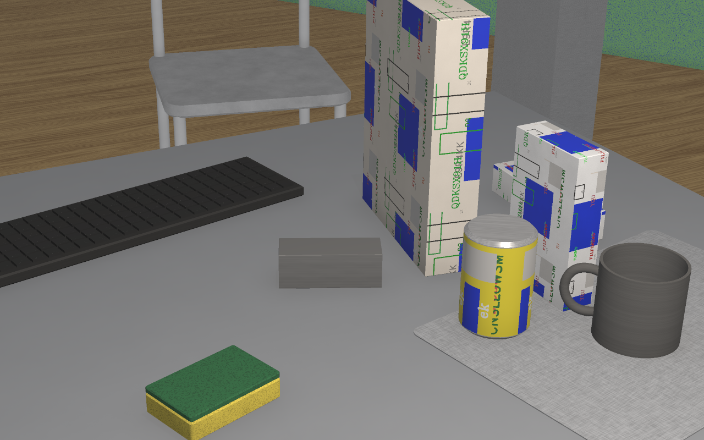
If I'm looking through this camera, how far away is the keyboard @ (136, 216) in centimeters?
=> about 137.5 cm
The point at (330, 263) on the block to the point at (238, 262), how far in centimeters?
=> about 12.6 cm
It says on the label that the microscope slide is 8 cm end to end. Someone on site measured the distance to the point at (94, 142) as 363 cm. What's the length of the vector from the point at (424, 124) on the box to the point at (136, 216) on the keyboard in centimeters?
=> about 38.2 cm
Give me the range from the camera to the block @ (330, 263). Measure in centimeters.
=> about 124.3 cm
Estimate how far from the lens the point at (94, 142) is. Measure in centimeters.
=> 363 cm
